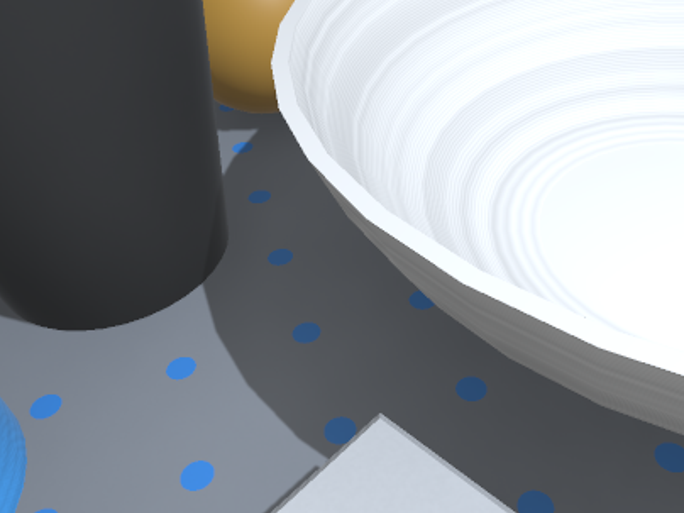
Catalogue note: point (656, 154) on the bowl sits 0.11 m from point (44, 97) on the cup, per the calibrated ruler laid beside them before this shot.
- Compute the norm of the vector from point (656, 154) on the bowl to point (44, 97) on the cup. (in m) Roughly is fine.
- 0.11 m.
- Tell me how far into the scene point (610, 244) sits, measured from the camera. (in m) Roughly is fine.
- About 0.11 m.
